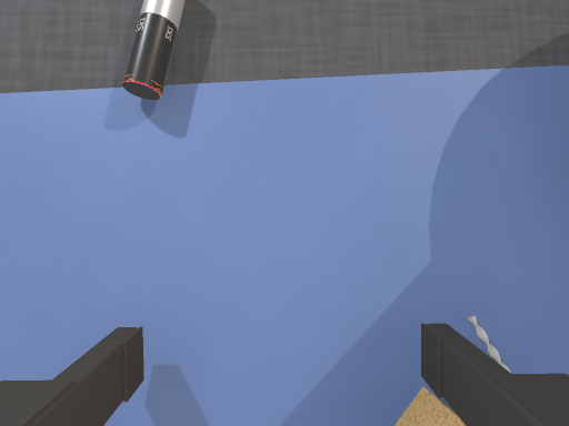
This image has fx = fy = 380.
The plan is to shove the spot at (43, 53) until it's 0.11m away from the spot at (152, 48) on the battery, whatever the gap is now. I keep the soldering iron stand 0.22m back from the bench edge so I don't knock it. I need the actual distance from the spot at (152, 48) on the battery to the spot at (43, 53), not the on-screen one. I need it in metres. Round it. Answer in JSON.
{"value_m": 0.05}
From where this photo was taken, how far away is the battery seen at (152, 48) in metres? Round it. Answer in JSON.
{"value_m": 0.14}
